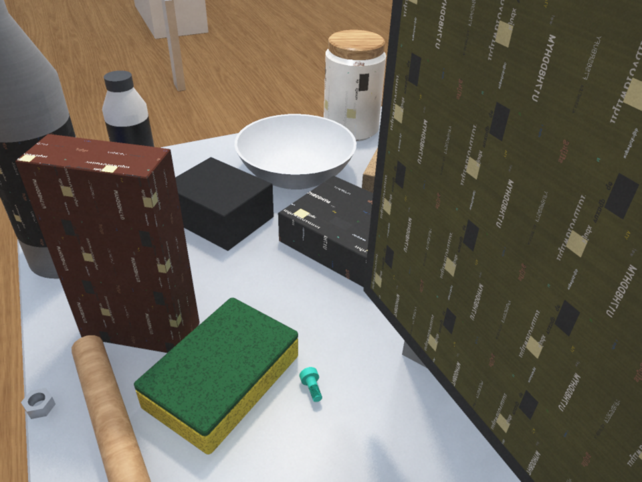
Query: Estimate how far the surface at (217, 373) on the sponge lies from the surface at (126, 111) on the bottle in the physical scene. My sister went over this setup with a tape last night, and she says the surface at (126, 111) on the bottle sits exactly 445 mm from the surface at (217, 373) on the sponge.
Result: Straight line: 445 mm.
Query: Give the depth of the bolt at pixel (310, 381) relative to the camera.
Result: Depth: 559 mm.
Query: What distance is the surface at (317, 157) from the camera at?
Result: 913 mm from the camera.
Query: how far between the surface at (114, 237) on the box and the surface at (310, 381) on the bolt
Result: Straight line: 236 mm.
